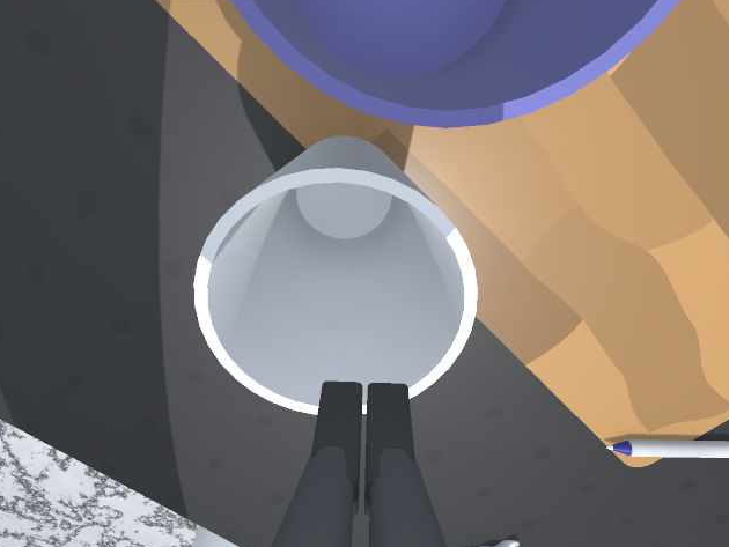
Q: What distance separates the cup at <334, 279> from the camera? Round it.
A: about 18 cm
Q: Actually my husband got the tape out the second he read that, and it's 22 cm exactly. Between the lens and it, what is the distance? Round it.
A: 22 cm
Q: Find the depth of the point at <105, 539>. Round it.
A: about 199 cm
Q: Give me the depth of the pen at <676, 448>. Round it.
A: about 32 cm
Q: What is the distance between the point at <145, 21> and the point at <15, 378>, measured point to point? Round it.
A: about 23 cm
